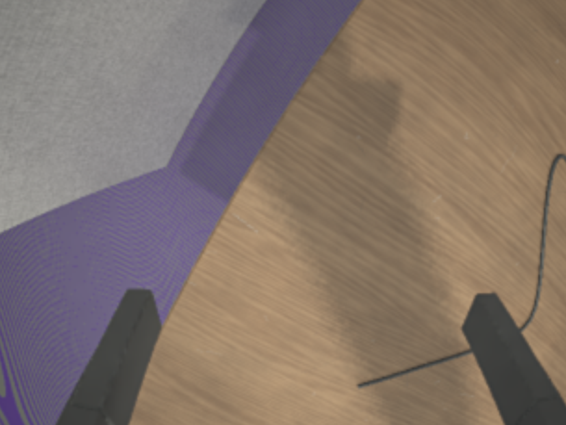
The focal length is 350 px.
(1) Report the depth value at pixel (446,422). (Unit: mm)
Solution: Around 261 mm.
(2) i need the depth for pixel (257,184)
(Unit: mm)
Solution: Around 220 mm.
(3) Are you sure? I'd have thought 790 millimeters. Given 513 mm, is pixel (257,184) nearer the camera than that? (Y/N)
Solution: Y.
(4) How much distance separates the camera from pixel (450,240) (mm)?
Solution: Around 220 mm.
